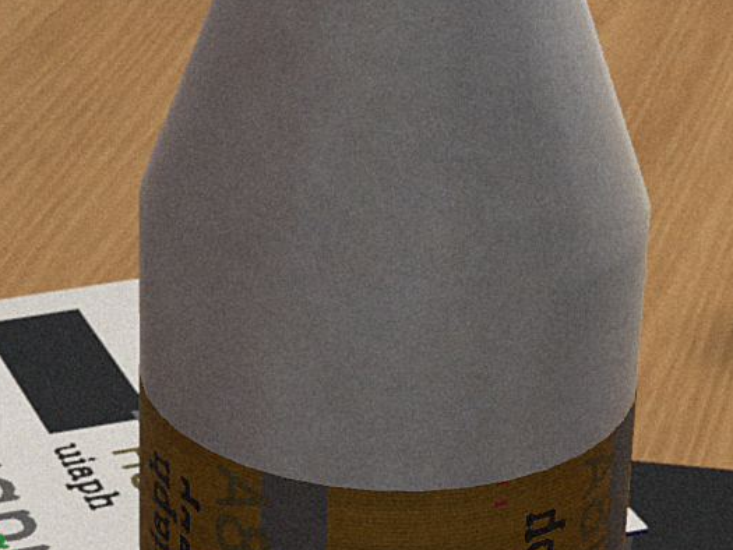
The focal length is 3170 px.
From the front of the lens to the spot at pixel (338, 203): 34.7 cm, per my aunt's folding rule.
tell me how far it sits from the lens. That's 34.7 cm.
